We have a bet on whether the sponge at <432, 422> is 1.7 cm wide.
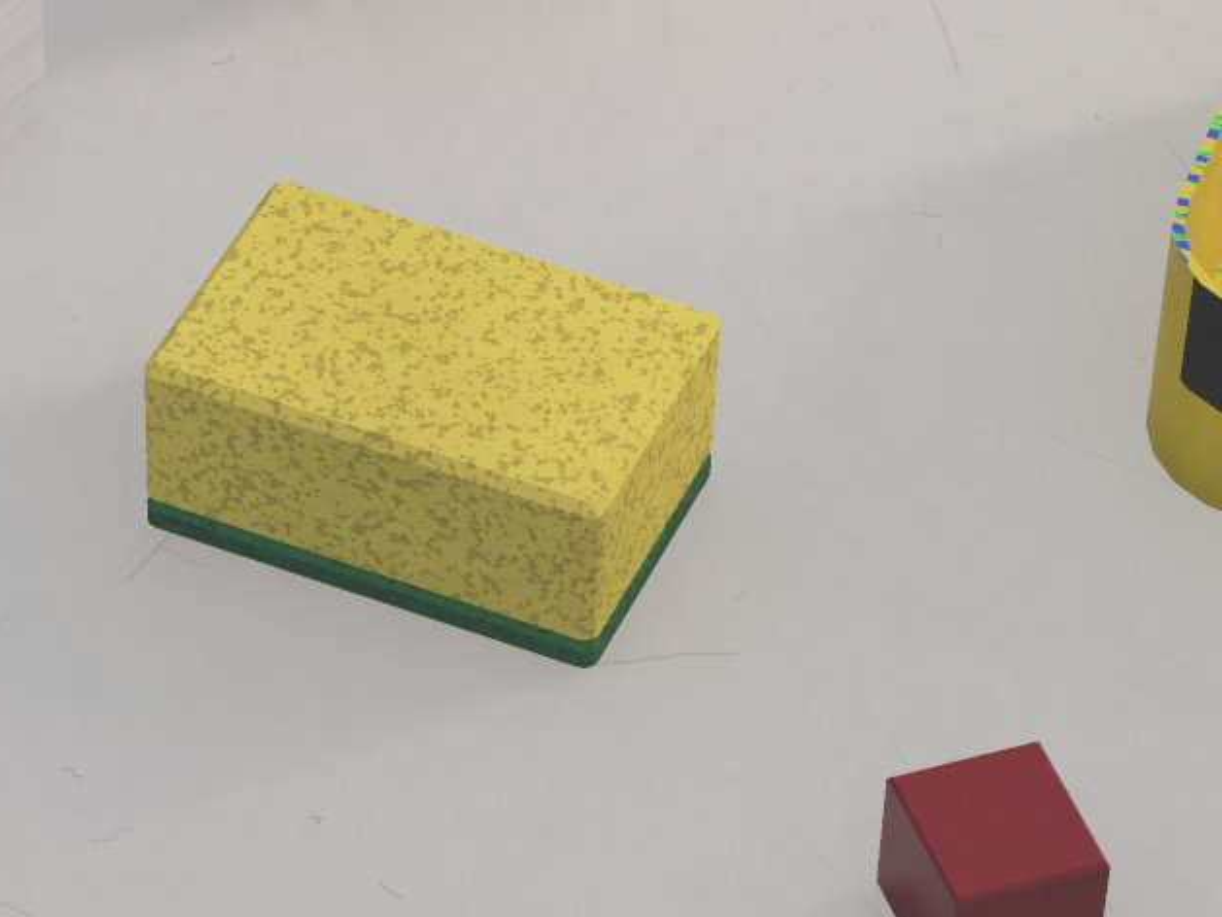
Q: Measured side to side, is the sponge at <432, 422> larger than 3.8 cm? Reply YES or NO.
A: YES
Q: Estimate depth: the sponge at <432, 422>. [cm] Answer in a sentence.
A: The distance from the camera to the sponge at <432, 422> is 112 cm.
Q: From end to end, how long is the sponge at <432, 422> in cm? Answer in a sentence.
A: The span of the sponge at <432, 422> along its longest direction is 10.1 cm.
